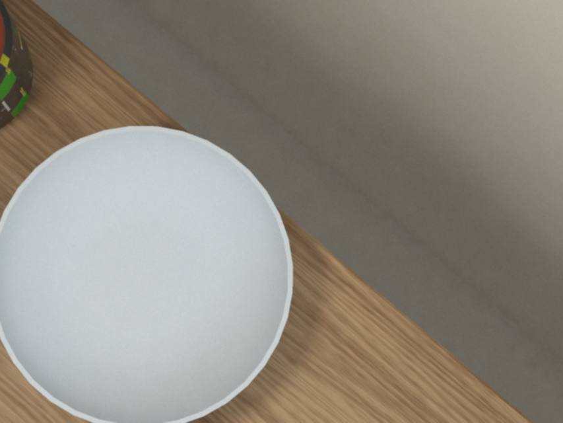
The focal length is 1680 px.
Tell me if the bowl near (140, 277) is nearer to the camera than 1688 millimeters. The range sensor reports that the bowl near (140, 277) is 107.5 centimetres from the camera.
yes
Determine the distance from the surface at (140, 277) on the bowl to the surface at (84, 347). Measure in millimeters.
Straight line: 58 millimeters.
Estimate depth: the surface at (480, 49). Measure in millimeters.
1077 millimeters from the camera.
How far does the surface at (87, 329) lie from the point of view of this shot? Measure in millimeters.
Depth: 1070 millimeters.
